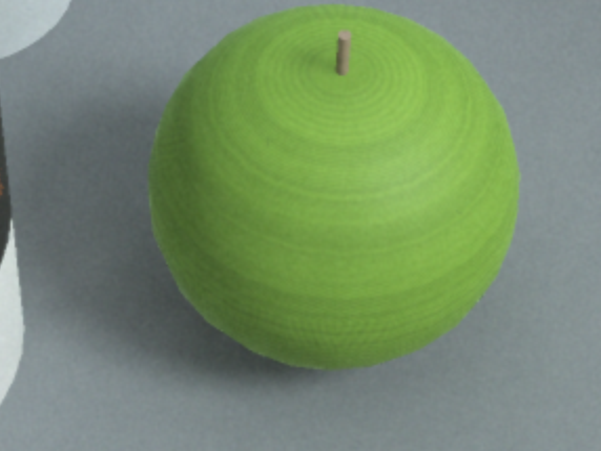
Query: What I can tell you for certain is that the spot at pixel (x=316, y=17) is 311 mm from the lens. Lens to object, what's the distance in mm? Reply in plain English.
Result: The stated value is 311 mm.
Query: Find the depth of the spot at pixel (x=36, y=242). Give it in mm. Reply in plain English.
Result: 347 mm.
